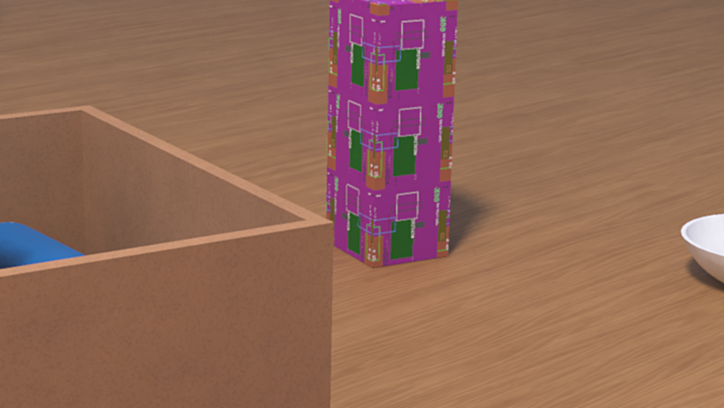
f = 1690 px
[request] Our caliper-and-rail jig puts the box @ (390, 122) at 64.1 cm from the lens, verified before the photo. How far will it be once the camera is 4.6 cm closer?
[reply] 59.5 cm
